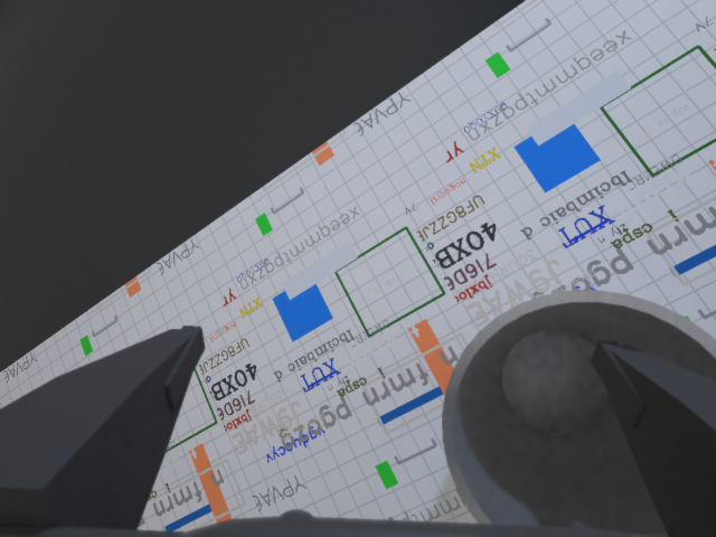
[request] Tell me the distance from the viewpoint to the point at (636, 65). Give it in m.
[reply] 0.206 m
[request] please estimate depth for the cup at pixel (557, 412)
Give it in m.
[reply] 0.2 m
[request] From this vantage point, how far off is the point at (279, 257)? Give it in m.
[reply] 0.257 m
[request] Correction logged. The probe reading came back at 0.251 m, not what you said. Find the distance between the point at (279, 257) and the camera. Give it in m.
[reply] 0.251 m
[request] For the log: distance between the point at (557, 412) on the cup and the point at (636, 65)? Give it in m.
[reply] 0.159 m
